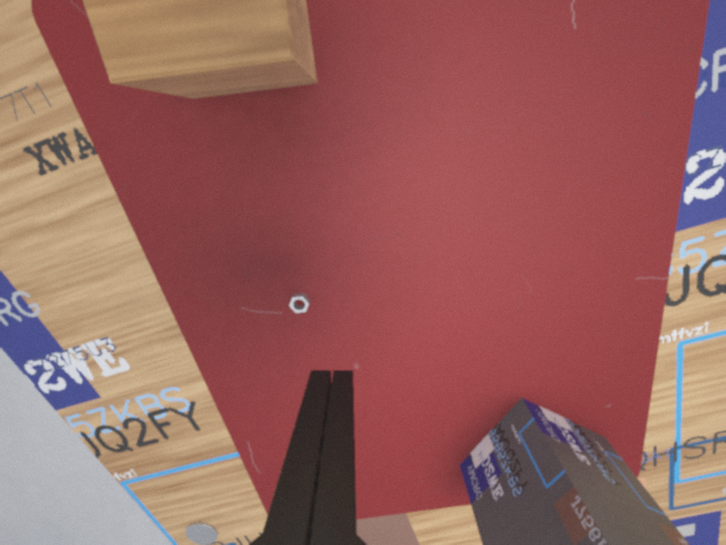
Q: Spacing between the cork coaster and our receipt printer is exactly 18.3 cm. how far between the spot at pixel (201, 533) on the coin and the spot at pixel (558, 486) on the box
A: 26.6 cm
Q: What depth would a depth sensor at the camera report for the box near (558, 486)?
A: 17.2 cm
